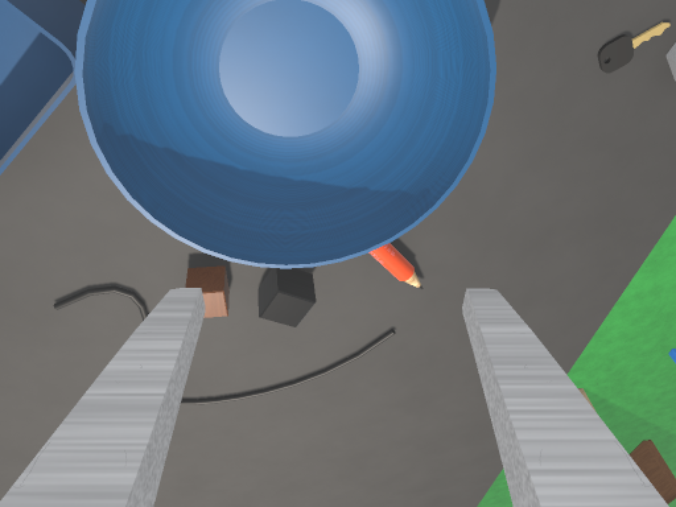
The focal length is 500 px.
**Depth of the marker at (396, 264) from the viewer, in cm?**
roughly 37.7 cm

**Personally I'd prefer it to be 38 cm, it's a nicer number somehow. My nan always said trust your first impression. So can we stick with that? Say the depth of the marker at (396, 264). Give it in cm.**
roughly 37.7 cm

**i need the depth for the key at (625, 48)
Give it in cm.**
roughly 29.7 cm

